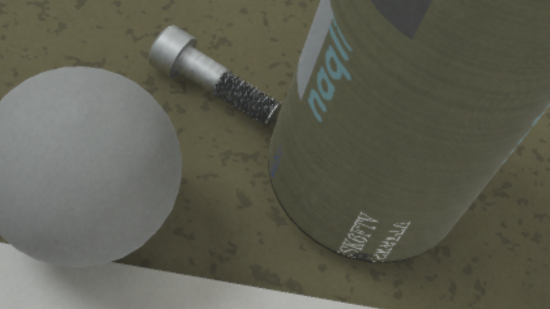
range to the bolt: 22.5 cm.
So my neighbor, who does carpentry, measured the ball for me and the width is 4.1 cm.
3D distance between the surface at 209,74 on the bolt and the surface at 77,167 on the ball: 6.7 cm.
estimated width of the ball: 4.1 cm.
